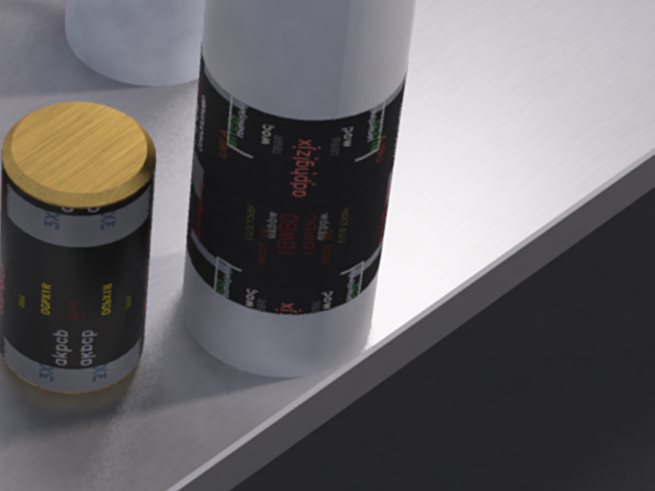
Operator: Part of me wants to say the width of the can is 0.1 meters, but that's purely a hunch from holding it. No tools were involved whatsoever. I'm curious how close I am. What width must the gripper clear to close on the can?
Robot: 0.06 meters
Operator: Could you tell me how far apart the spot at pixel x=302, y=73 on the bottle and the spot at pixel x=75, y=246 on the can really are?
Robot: Around 0.13 meters.
